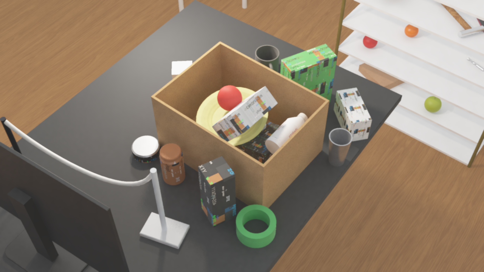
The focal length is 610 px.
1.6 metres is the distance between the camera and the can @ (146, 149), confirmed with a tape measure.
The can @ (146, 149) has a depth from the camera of 1.6 metres.
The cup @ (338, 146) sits 1.5 metres from the camera.
